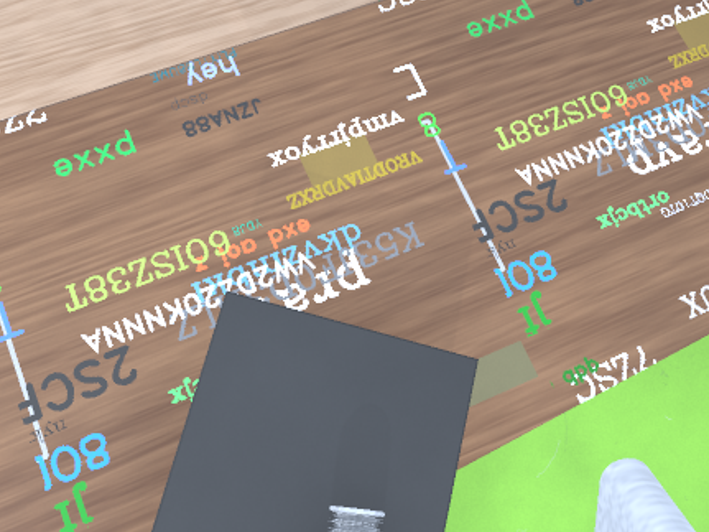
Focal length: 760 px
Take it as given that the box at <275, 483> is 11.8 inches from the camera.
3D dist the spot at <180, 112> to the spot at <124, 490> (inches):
7.7
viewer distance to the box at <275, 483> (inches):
11.8
